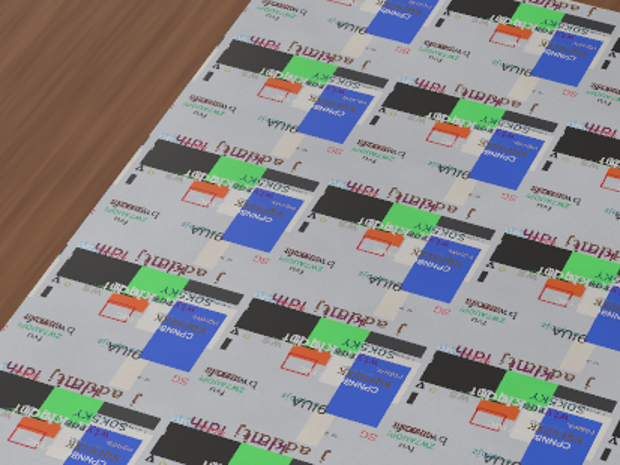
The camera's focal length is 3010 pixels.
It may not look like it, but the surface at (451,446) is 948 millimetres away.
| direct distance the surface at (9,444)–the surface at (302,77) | 215 millimetres. |
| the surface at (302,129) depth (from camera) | 1072 millimetres. |
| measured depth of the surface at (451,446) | 948 millimetres. |
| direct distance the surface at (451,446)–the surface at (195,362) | 90 millimetres. |
